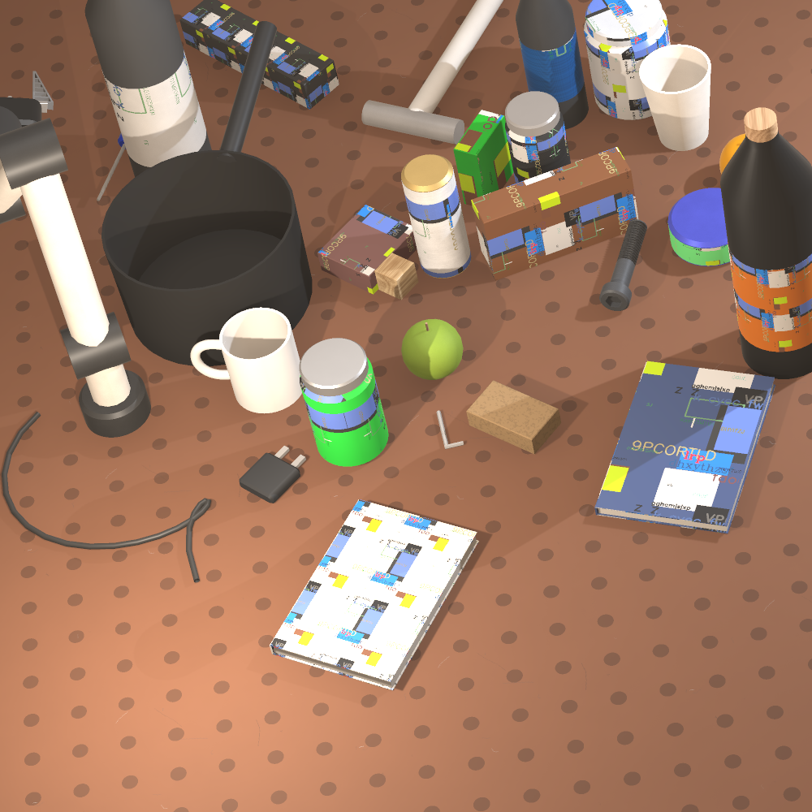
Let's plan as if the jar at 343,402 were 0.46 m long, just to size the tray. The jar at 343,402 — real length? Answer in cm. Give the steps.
Depth: about 331.3 cm
Edge pixels: (326, 339), (360, 464)
Apparent size = sqrt((360 - 326)^2 + (464 - 339)^2) = 130 px
Focal length: about 3400 px
Physical size = depth * apparent size / focal length = 331.3 * 130 / 3400 = 12.7 cm
